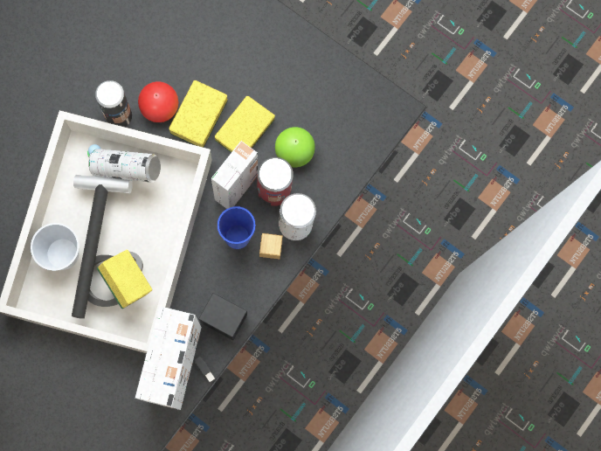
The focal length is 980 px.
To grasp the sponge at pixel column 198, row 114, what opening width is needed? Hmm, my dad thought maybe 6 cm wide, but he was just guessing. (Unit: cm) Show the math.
Distance from the camera ≈ 192.5 cm
Endpoints: (180, 105), (215, 122)
Apparent size = √((215 − 180)² + (122 − 105)²) = 39 px
Actual size = distance from the camera × apparent size ÷ focal length = 192.5 × 39 ÷ 980 = 7.7 cm
